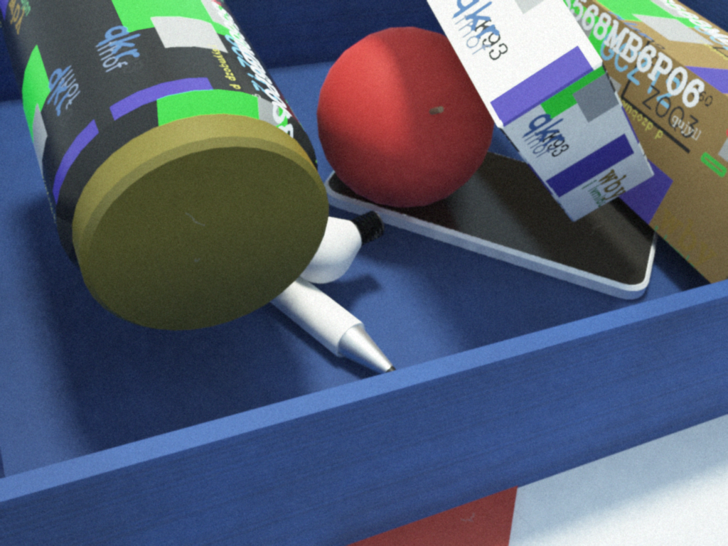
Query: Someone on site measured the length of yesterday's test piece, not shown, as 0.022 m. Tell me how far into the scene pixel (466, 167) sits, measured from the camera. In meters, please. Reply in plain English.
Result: I'd estimate 0.358 m.
